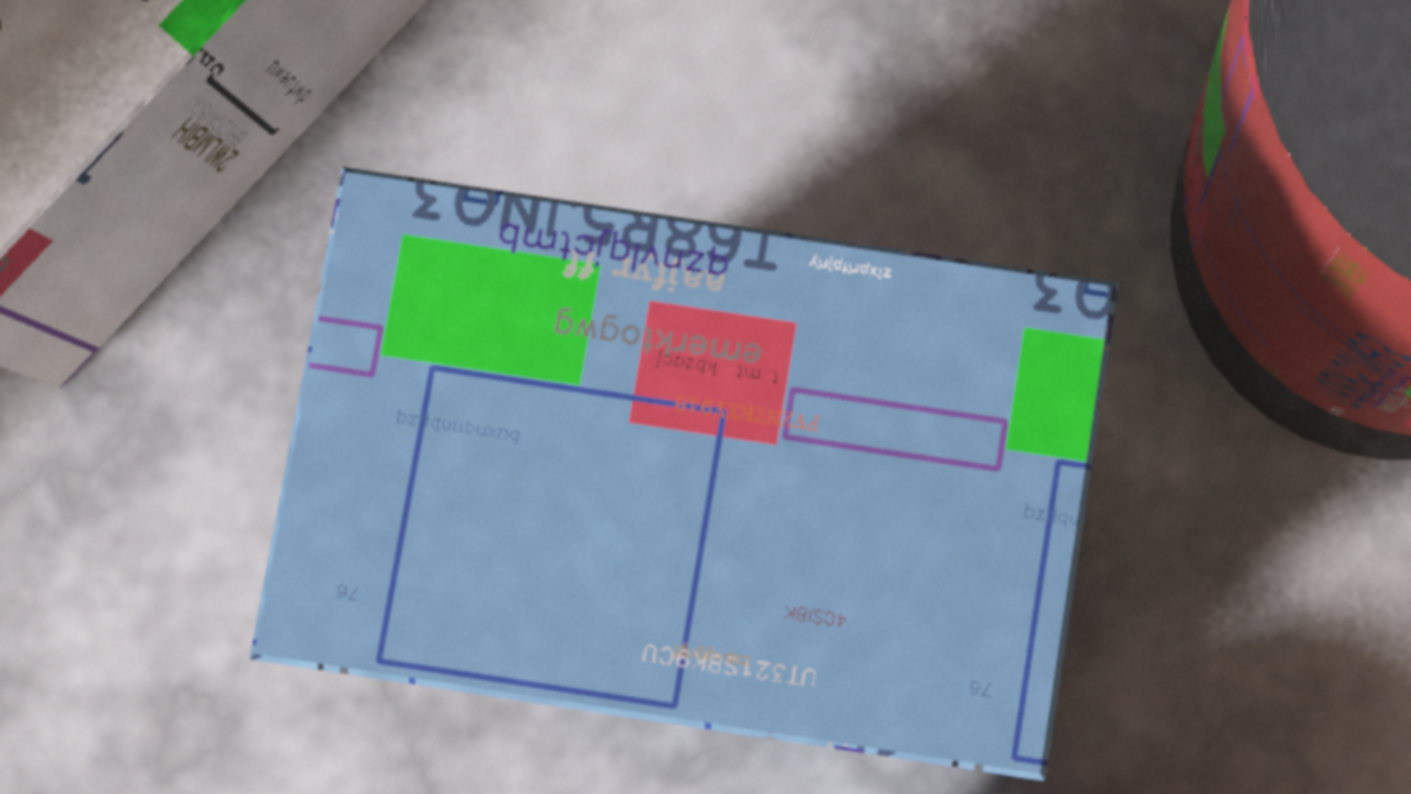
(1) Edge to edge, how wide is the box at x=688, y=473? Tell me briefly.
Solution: Roughly 62 millimeters.
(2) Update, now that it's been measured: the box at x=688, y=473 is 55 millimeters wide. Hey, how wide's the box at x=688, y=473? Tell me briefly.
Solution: From what you told me, 55 millimeters.
